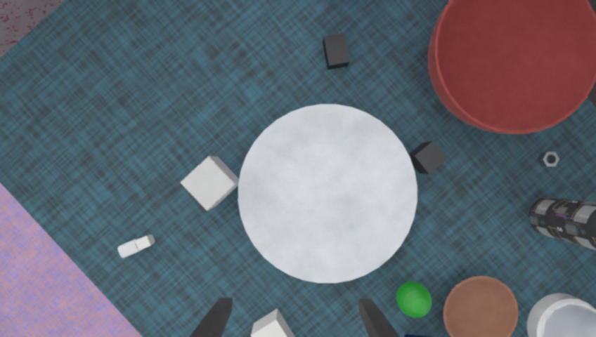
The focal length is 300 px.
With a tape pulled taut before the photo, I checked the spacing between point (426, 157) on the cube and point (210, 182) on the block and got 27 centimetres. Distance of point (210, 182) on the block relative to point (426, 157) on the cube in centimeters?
27 centimetres
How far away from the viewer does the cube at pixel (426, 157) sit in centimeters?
approximately 38 centimetres
